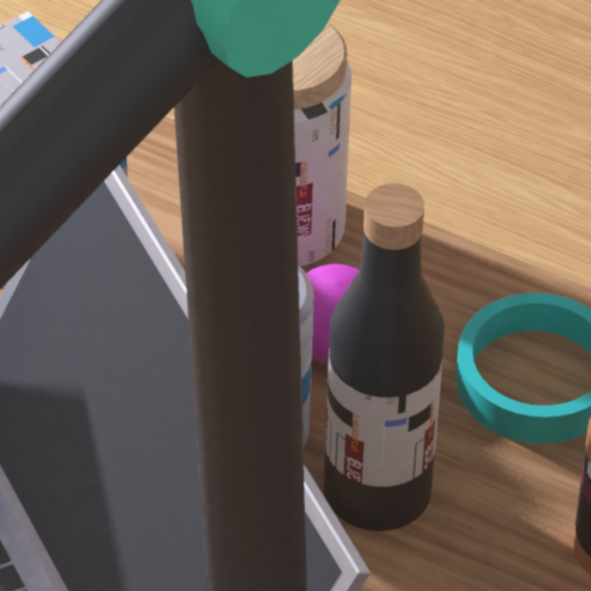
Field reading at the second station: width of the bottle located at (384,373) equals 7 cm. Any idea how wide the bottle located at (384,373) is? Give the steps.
Real span ≈ 7.0 cm (from the question)
No estimate is needed, so the answer is 7.0 cm.
